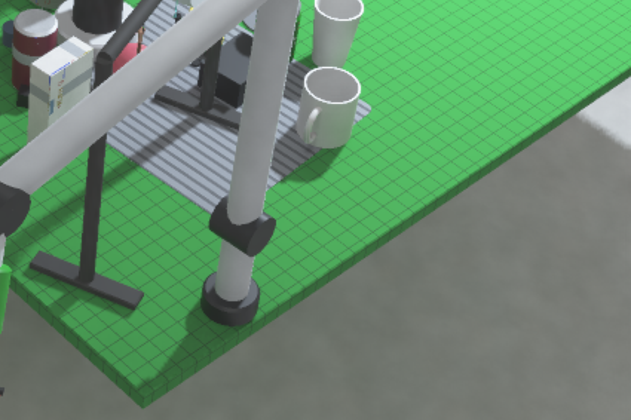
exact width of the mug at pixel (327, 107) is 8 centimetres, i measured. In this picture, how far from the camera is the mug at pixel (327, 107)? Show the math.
Physical size = 8.0 cm (given)
Opposite edges: (299, 101), (355, 113)
Apparent size = √((355 - 299)² + (113 - 101)²) = 57 px
Focal length ≈ 1720 px
Depth = focal length · physical size / apparent size = 1720 · 8.0 / 57 = 241.4 cm
